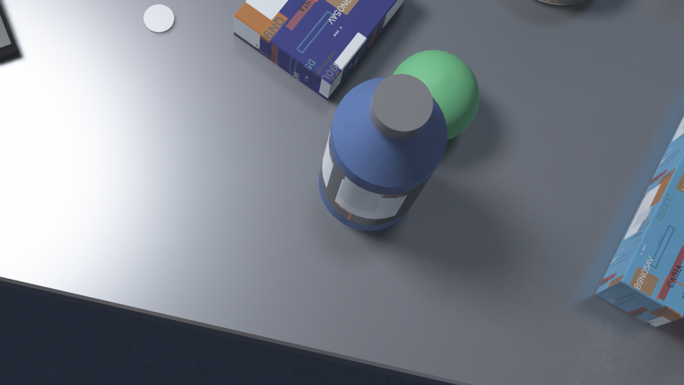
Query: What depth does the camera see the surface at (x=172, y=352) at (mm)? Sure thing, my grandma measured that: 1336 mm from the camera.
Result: 1336
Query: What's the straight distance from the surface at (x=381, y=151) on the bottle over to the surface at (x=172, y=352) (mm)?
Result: 951
